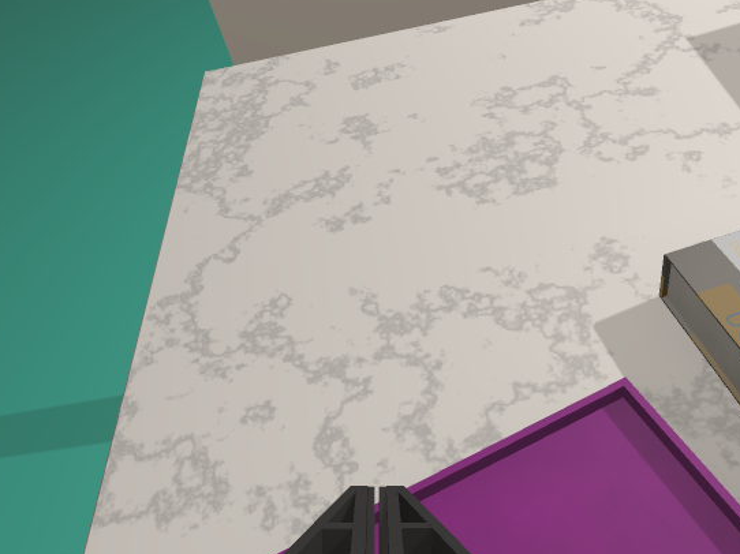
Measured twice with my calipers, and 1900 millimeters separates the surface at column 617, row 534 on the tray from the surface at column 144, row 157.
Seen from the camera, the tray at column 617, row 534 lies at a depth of 266 millimeters.
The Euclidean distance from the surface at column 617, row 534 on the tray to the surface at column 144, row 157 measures 1900 millimeters.
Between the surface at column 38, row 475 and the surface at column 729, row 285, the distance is 1288 millimeters.
